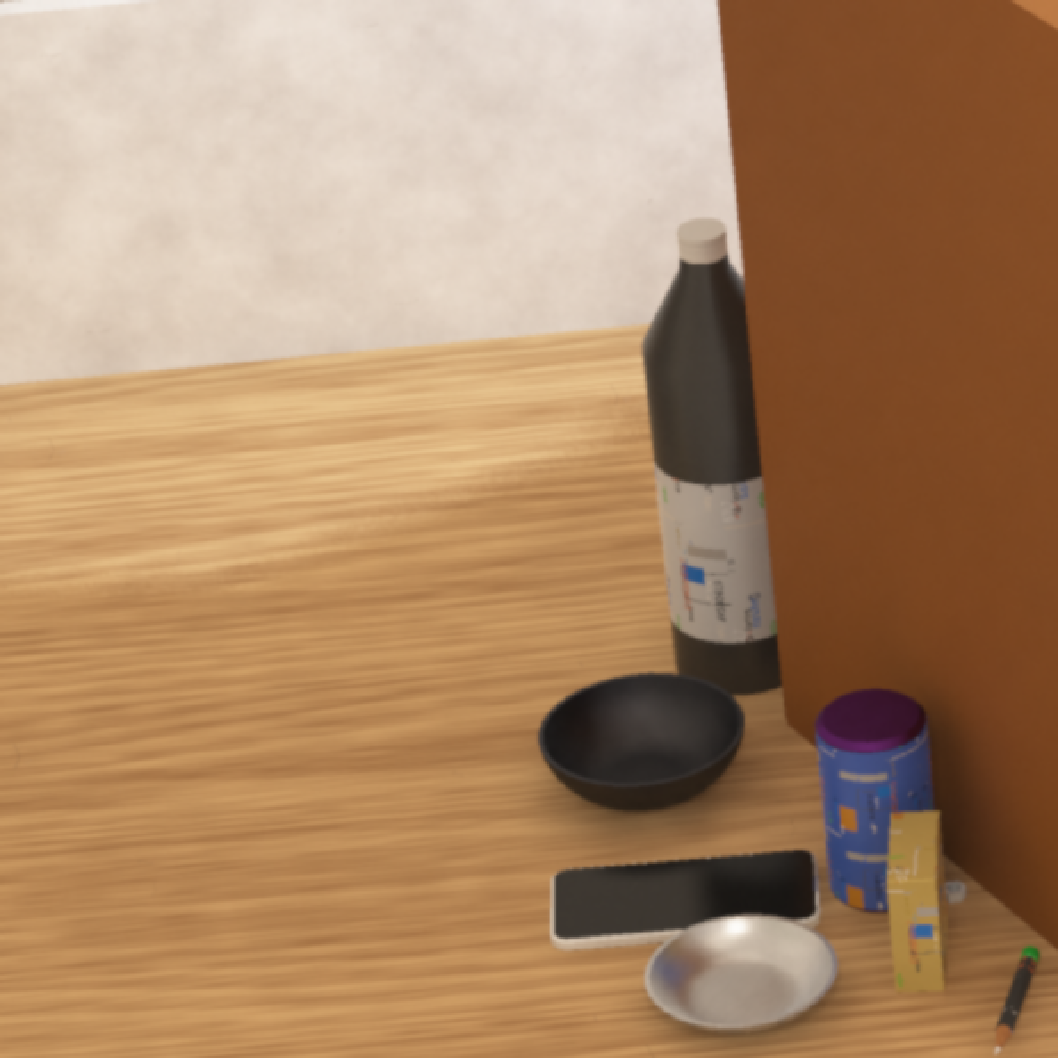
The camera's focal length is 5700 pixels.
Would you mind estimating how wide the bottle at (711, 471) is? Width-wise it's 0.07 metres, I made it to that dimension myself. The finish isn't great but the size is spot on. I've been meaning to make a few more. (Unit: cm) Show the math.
Physical size ≈ 7.0 cm (given)
So the width is 7.0 cm.
